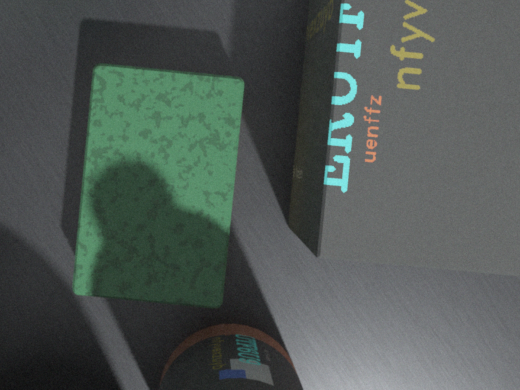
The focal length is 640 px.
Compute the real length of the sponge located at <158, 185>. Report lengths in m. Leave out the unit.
0.089
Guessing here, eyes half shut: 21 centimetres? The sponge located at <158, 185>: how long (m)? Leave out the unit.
0.089
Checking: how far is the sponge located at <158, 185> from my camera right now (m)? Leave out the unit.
0.243
